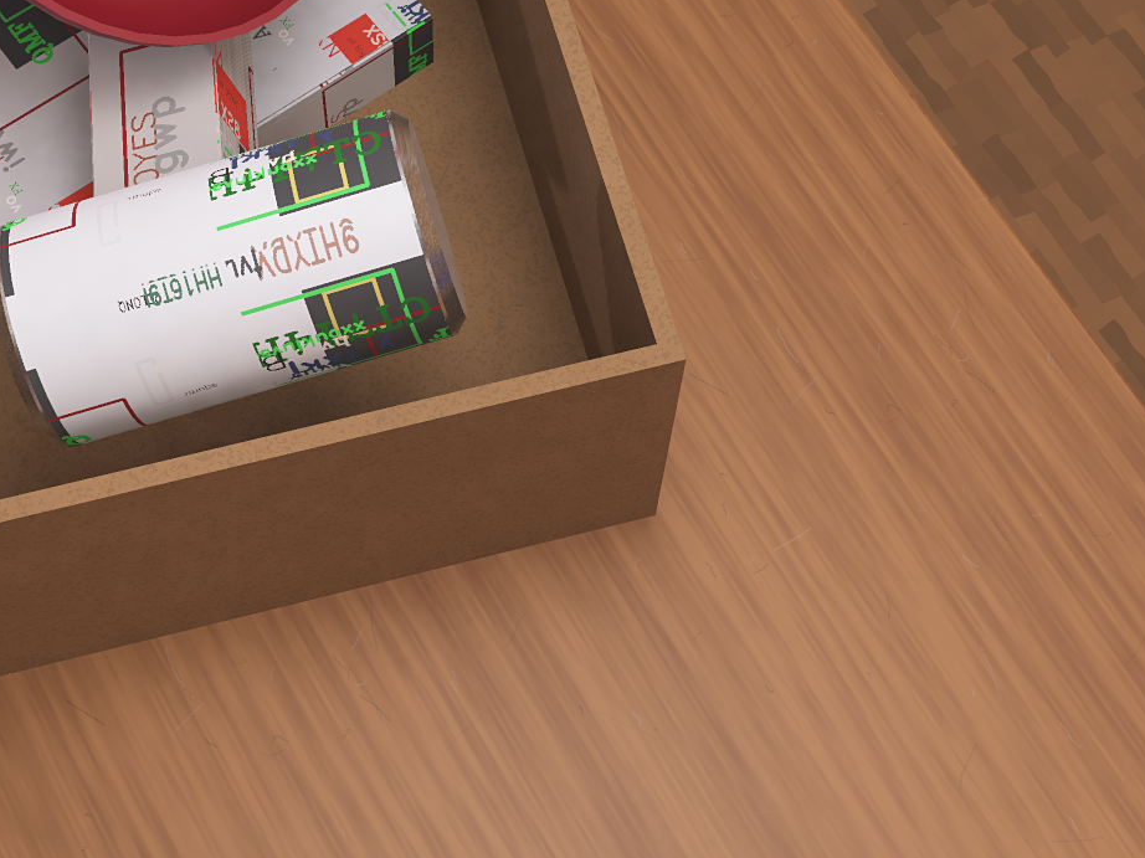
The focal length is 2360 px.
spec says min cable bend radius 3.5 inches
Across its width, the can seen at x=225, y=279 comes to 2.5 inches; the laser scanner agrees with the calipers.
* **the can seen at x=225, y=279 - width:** 2.5 inches.
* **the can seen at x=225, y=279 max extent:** 4.8 inches.
